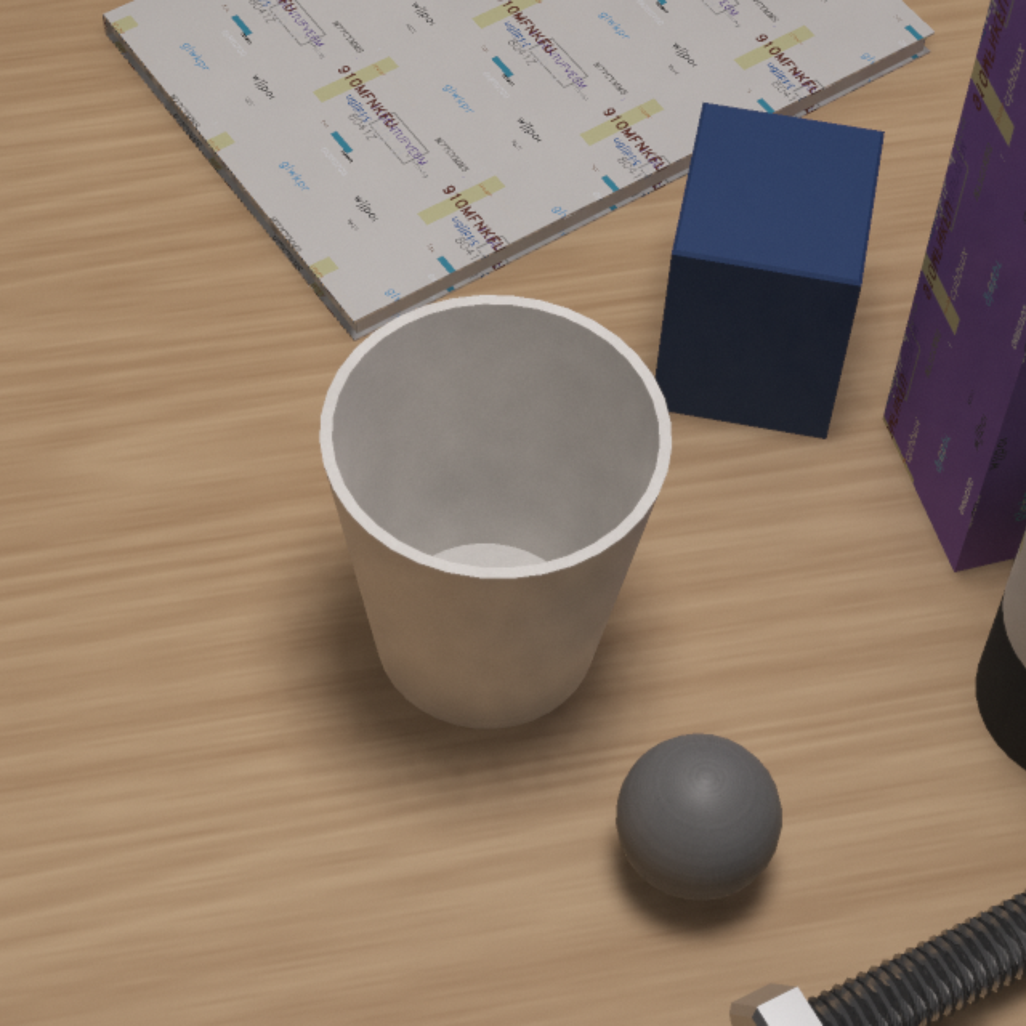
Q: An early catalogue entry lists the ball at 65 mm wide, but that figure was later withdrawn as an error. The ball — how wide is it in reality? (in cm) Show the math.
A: Depth: about 64.6 cm
Endpoints: (640, 757), (757, 875)
Size in pixels = sqrt((757 - 640)^2 + (875 - 757)^2) = 166 px
Focal length: about 2540 px
Physical size = depth * size in pixels / focal length = 64.6 * 166 / 2540 = 4.2 cm
